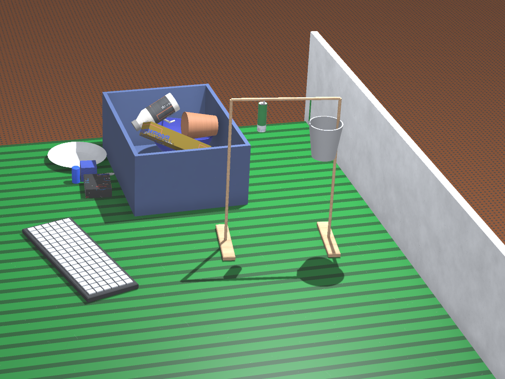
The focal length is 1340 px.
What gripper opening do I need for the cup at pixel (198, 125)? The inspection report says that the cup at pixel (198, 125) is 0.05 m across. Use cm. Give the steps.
True size = 5.0 cm (your figure)
There's nothing to calculate: the width is 5.0 cm.
